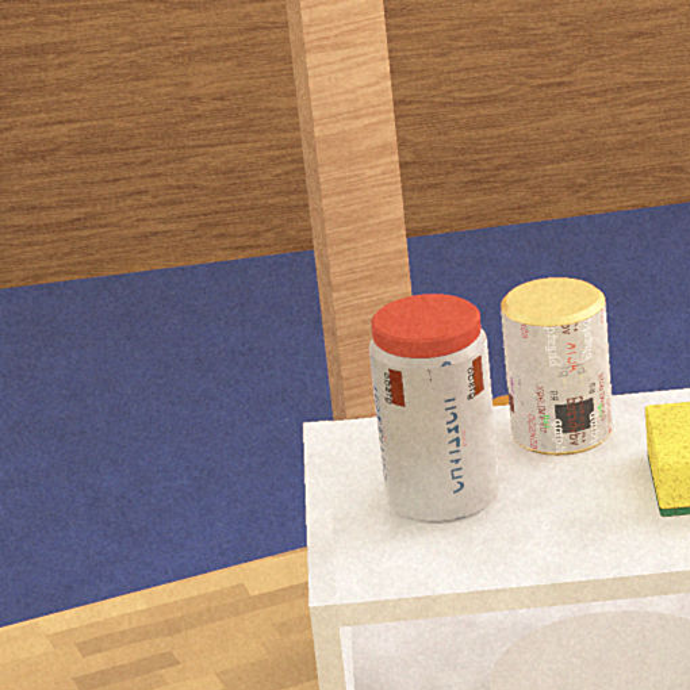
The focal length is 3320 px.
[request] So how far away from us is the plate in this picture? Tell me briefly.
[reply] Estimated at 2.43 m.
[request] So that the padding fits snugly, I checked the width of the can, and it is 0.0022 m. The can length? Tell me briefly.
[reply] Approximately 0.13 m.
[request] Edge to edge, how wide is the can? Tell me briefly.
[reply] It looks closer to 0.07 m, so I'd double-check that 0.0022 m.
